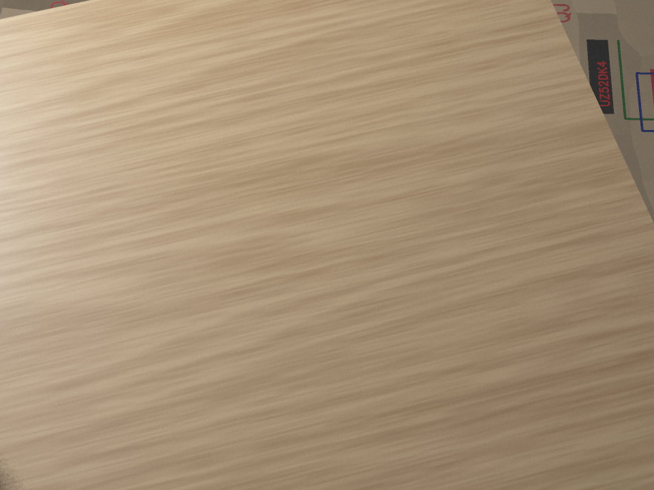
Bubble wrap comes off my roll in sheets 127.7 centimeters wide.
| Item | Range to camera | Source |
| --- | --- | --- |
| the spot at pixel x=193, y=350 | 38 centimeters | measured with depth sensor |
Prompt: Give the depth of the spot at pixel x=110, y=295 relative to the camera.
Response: The camera is 39 centimeters from the spot at pixel x=110, y=295.

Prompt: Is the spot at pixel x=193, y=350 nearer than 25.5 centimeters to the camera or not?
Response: nope

